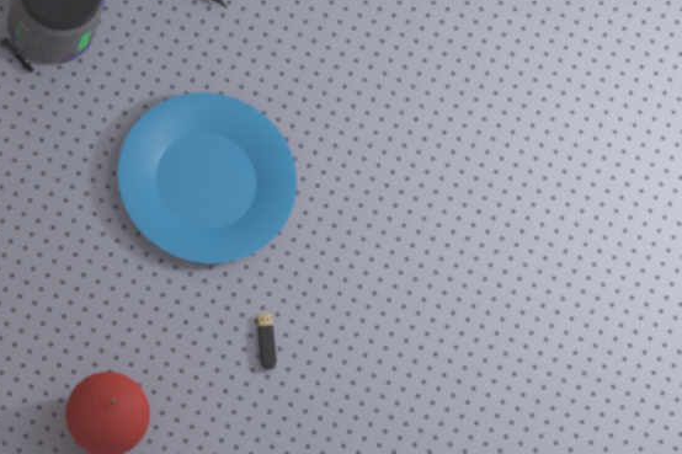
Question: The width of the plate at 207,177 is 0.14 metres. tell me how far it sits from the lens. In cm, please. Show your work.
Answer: True size = 14.0 cm, as given
Edge pixels: (118, 177), (296, 177)
Size in the image = 296 - 118 = 178 px
Focal length ≈ 3840 px
Depth = focal length × true size / size in the image = 3840 × 14.0 / 178 = 302.0 cm
